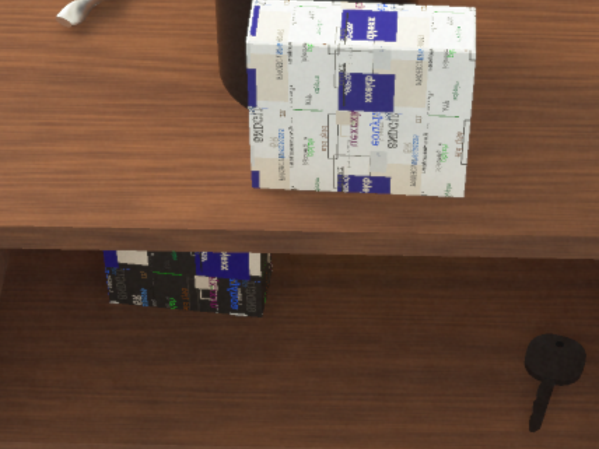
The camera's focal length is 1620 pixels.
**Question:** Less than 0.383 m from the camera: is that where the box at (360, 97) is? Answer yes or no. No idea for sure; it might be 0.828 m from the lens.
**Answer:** no

